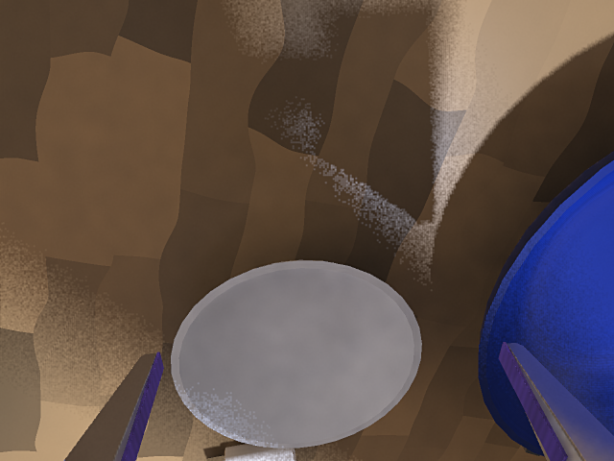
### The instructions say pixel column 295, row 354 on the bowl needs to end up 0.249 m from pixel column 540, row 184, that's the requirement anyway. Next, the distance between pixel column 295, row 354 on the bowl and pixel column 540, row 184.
Around 0.119 m

